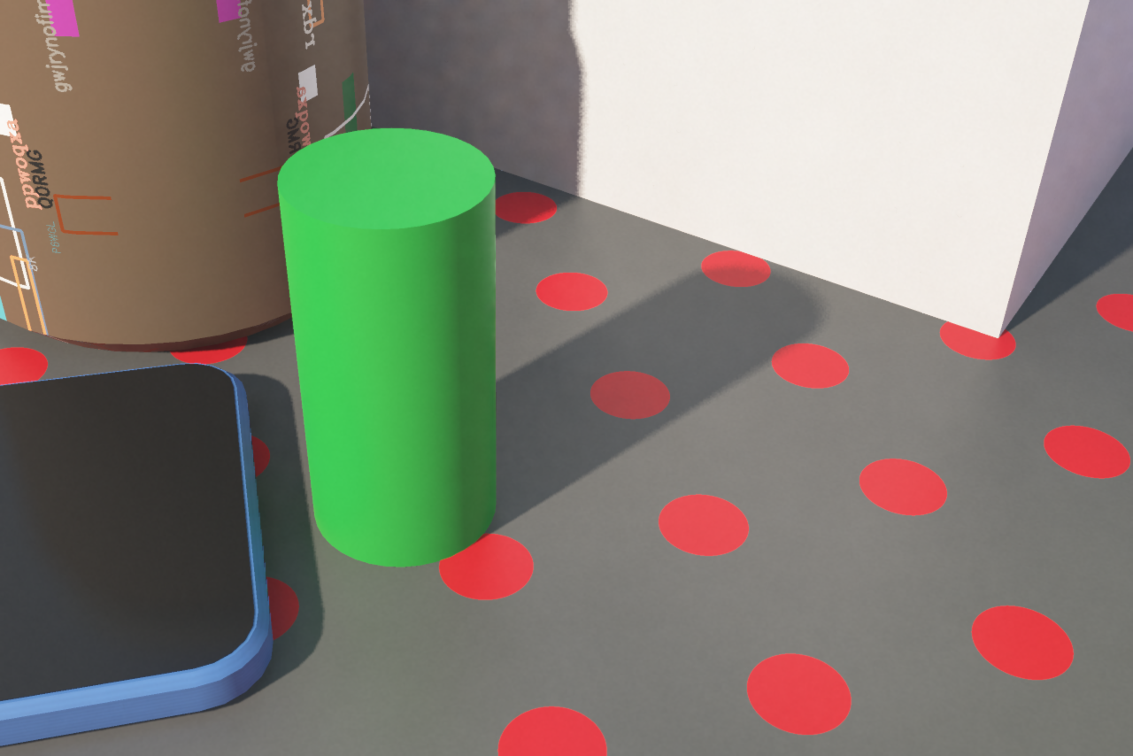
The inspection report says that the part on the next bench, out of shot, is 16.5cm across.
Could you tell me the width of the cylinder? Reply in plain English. The physical width of the cylinder comes out to 2.9cm.
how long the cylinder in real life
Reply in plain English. Along its longest axis, the cylinder measures 6.8cm.
